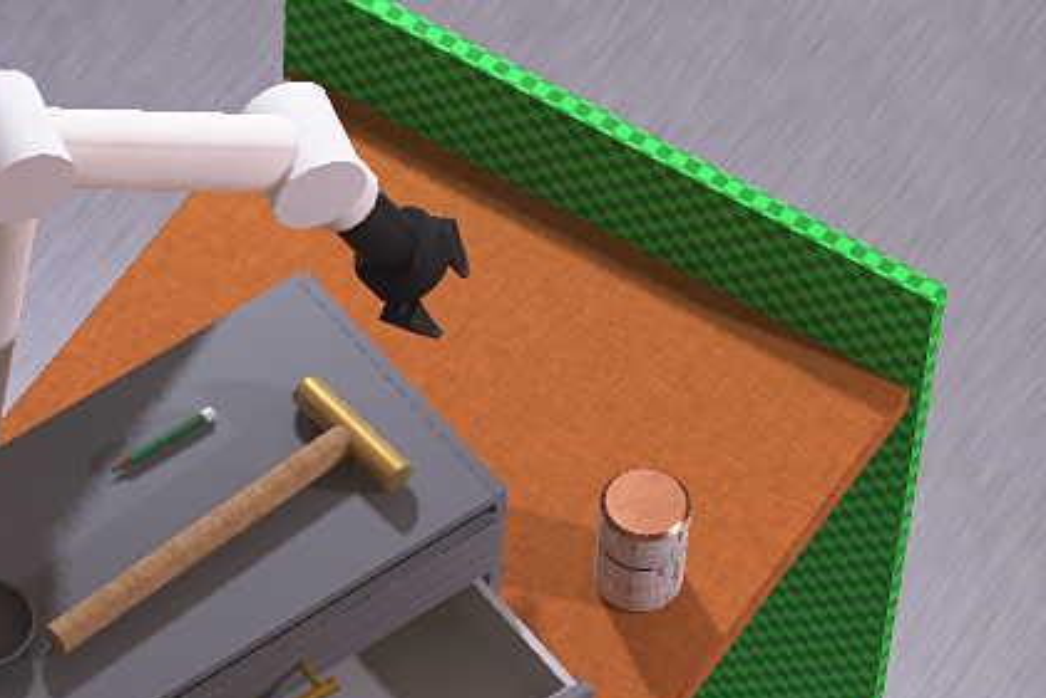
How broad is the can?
0.07m
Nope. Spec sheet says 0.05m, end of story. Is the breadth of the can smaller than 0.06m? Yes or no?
yes
